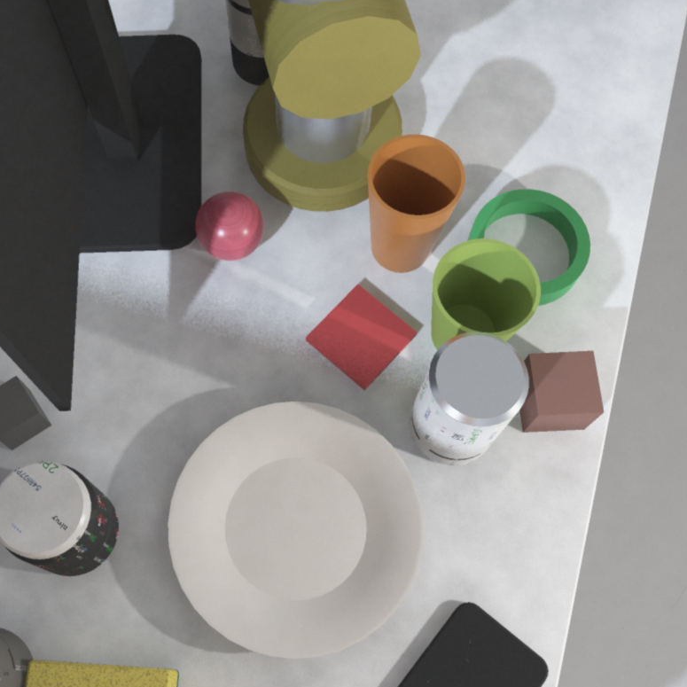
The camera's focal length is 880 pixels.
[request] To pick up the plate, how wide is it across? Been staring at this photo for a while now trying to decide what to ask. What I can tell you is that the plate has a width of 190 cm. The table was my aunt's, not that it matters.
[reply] 190 cm can't be right. It looks like about 187 mm.
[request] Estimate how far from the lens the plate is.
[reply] approximately 664 mm
